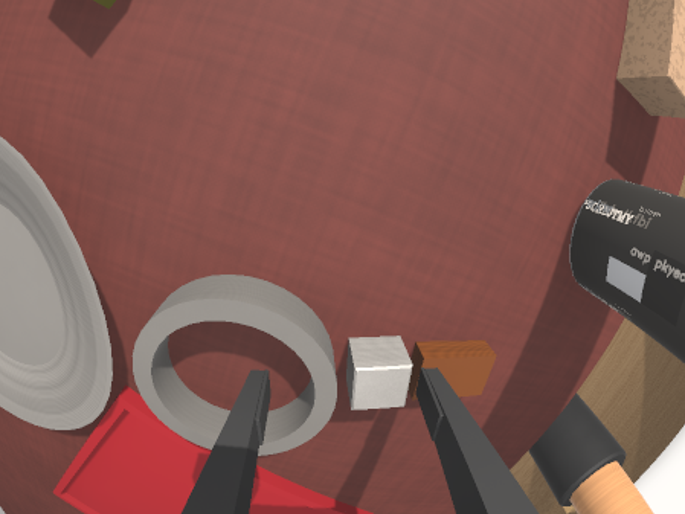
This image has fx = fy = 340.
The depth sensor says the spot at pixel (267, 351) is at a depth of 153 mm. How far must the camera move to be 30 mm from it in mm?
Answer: 123 mm.
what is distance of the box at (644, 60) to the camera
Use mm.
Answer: Around 102 mm.
